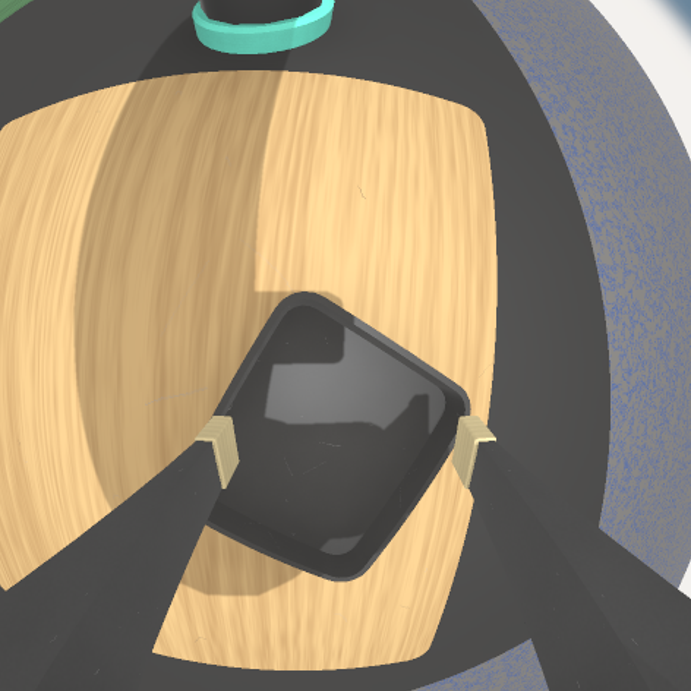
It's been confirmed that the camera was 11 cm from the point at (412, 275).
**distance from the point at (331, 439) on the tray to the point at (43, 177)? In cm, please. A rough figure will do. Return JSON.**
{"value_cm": 17}

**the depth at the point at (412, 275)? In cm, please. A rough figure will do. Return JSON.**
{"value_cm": 11}

